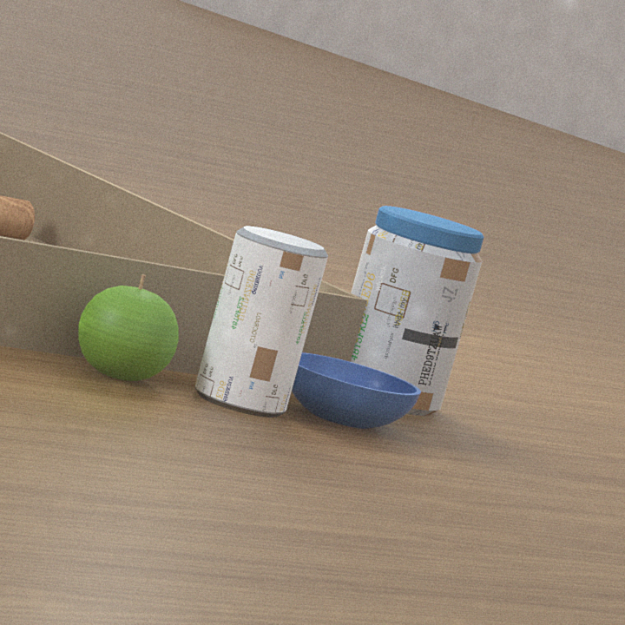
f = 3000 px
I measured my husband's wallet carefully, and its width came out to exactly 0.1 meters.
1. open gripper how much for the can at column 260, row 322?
~0.06 meters
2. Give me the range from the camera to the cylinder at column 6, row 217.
~2.55 meters
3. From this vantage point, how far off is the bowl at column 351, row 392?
~2.1 meters
